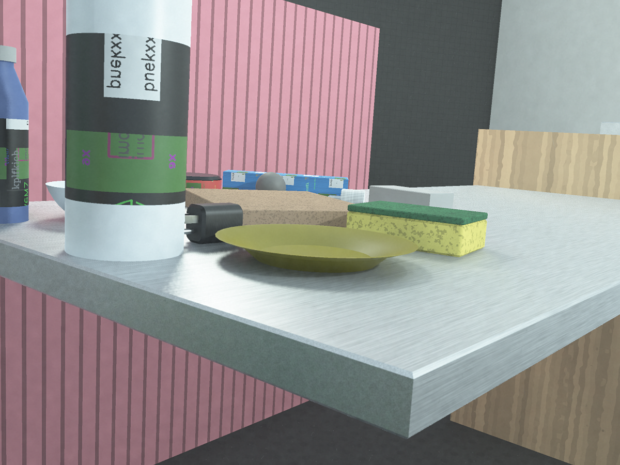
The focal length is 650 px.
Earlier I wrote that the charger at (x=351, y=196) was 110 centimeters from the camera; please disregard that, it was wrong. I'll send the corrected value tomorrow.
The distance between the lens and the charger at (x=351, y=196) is 89.3 centimeters.
